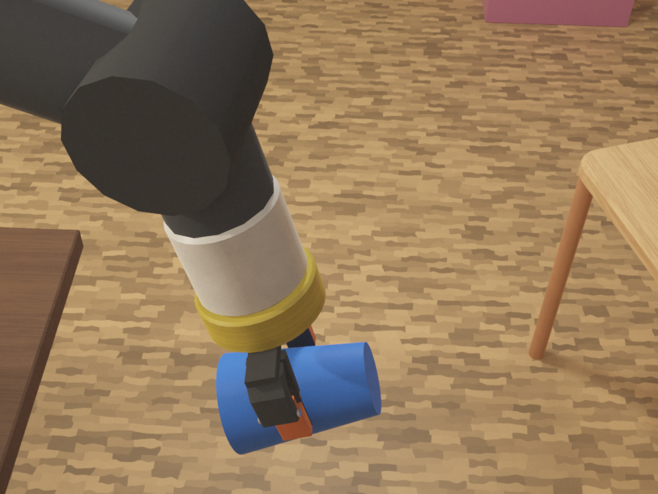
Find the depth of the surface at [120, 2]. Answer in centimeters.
247.7
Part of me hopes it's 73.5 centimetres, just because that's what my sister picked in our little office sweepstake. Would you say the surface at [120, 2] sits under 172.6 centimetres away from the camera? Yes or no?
no
